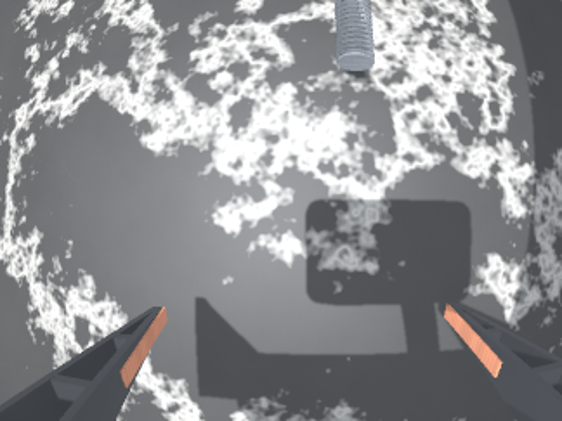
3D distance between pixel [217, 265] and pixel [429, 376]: 11 cm.
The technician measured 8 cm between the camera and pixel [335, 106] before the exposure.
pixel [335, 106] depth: 8 cm.
